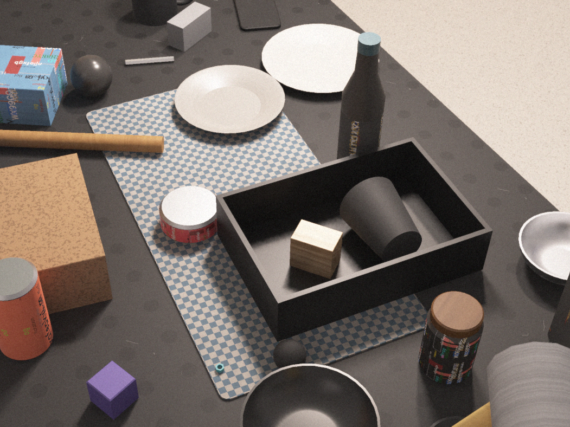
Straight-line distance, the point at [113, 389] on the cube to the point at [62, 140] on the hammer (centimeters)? I'd say 47.2 centimetres.
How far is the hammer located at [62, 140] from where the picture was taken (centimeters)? Maybe 137.4 centimetres.
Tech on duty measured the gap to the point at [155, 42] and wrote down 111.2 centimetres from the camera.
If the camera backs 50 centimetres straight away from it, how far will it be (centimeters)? That comes to 161.2 centimetres.
